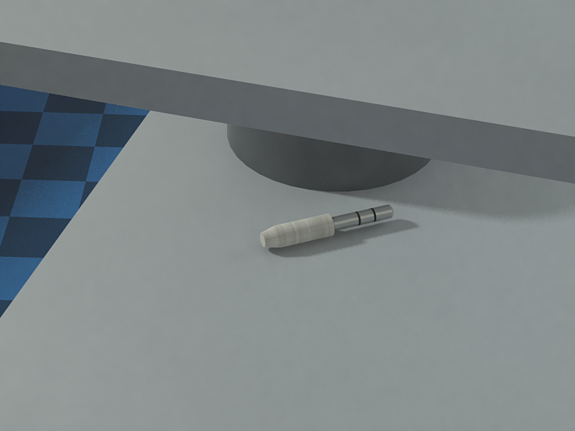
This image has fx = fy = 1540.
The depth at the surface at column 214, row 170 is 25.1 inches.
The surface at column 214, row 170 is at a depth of 25.1 inches.
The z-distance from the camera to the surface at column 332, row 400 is 20.6 inches.
